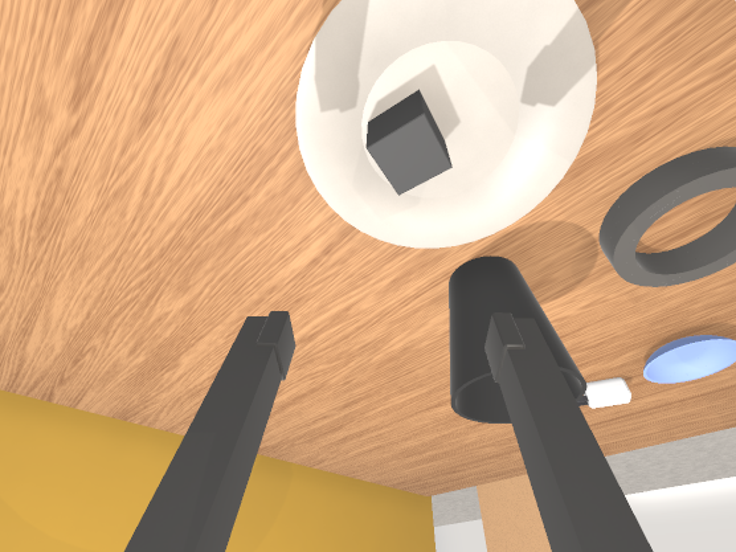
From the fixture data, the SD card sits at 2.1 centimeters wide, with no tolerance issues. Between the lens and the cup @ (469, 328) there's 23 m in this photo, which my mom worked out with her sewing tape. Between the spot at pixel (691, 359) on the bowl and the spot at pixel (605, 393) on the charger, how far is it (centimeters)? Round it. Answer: 10 centimeters
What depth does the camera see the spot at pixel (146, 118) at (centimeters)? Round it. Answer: 21 centimeters
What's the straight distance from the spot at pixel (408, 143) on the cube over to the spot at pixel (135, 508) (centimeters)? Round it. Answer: 61 centimeters
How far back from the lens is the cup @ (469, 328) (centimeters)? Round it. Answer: Roughly 23 centimeters. The 23 m figure must have the wrong number or unit.
